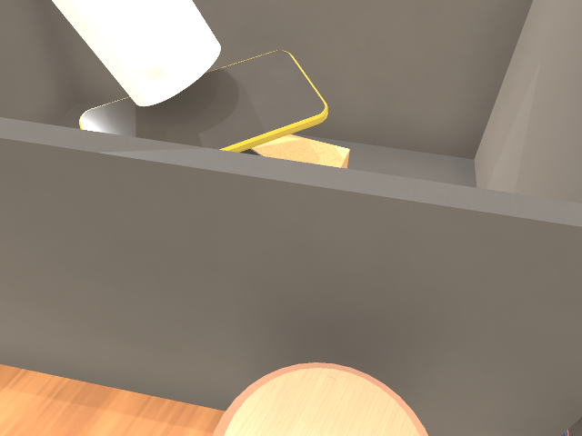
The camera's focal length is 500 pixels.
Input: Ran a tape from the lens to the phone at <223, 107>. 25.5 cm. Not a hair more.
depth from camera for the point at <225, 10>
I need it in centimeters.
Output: 28.9 cm
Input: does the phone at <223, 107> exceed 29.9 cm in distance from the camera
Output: no
